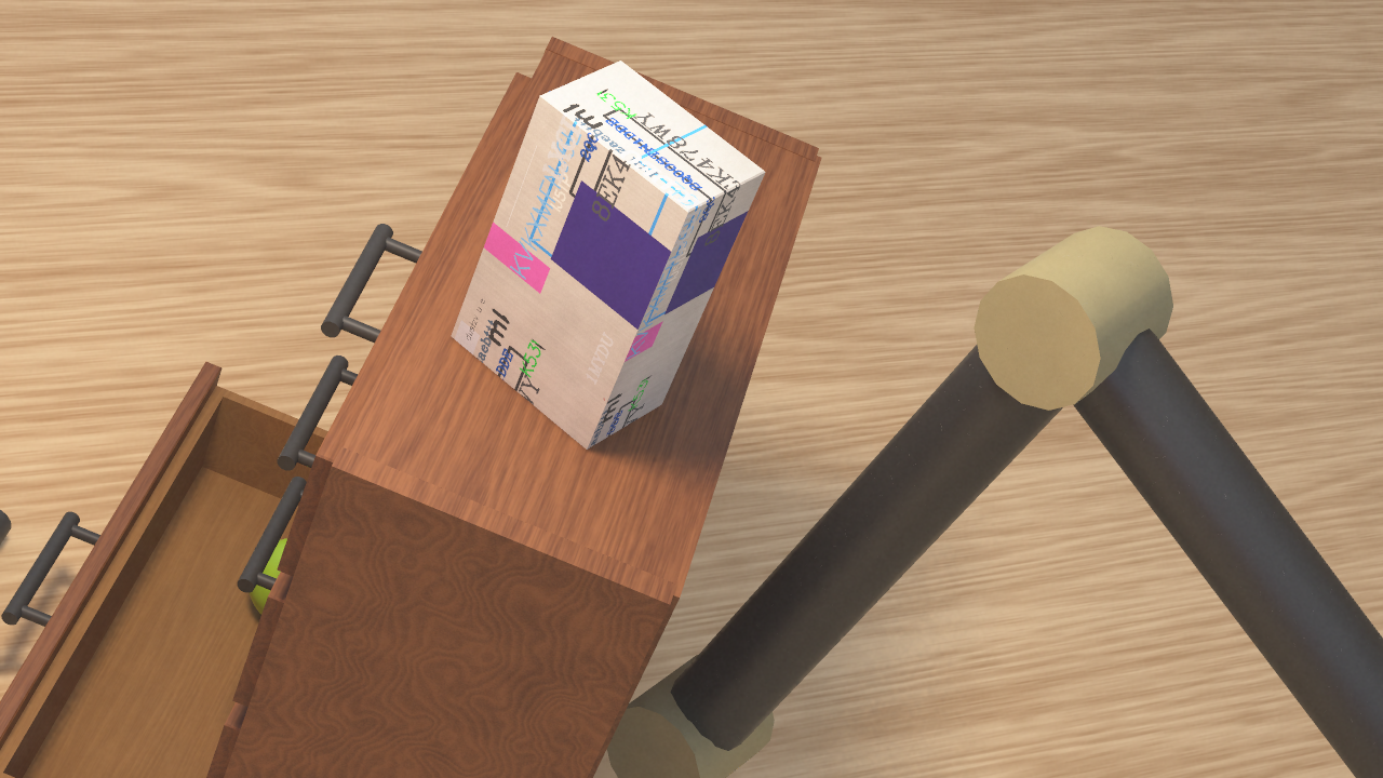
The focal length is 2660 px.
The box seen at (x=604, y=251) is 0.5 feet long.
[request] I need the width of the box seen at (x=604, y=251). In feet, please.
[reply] 0.3
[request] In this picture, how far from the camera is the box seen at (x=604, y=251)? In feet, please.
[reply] 3.7
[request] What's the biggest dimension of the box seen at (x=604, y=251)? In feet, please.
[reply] 0.5
